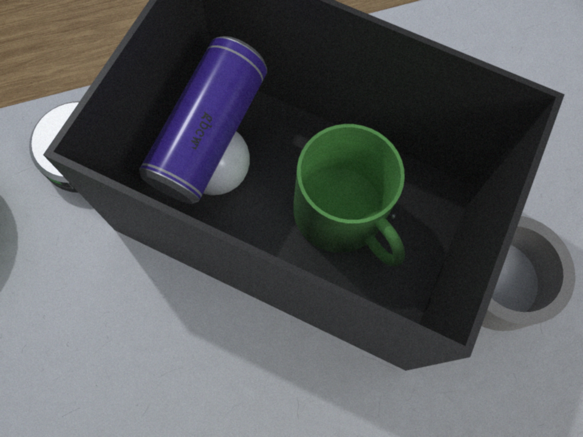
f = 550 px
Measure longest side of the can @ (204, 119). 13.8 cm
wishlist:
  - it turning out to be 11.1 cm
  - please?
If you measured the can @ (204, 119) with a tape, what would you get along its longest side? 13.8 cm
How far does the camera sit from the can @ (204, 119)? 42.6 cm
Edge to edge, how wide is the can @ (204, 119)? 5.1 cm
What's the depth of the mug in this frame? 52.9 cm
